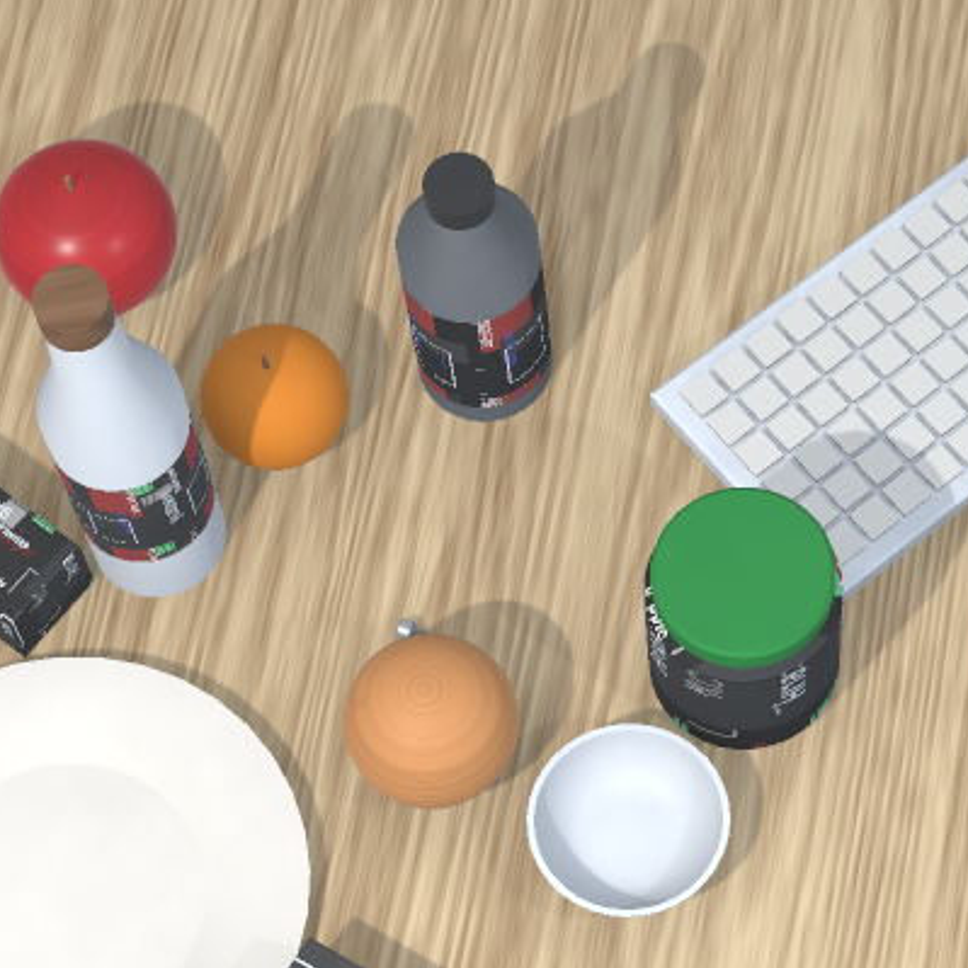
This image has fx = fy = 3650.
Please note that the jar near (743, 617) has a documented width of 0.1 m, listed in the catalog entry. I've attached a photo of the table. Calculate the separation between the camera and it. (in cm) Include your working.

Actual size ≈ 10.0 cm (as stated)
Edge pixels: (646, 618), (840, 618)
Size in pixels = 840 - 646 = 194 px
Distance = focal length · actual size / size in pixels = 3650 · 10.0 / 194 = 188.1 cm
